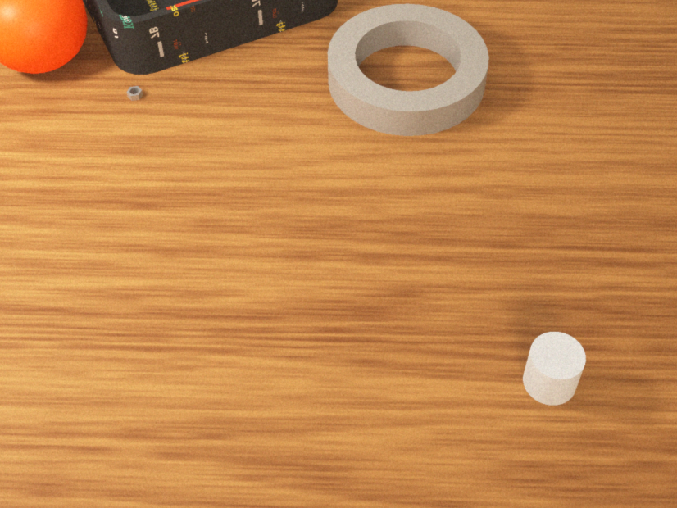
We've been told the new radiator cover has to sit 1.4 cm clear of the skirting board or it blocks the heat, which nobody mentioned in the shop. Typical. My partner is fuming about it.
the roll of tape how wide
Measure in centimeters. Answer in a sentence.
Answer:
Measured across, the roll of tape comes to 11.2 centimeters.
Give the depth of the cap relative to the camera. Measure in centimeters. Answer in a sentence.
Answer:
The distance from the camera to the cap is 51.5 centimeters.
